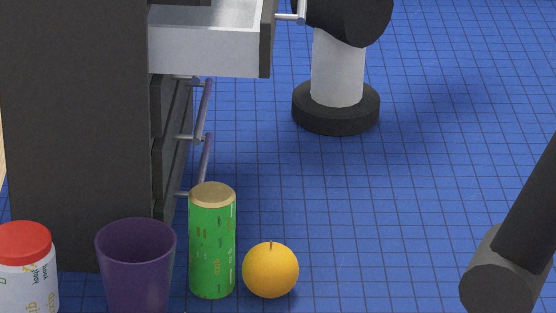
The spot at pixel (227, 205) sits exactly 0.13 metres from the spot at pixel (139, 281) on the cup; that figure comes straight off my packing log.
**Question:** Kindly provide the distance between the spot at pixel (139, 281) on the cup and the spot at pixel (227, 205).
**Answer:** Straight line: 0.13 metres.

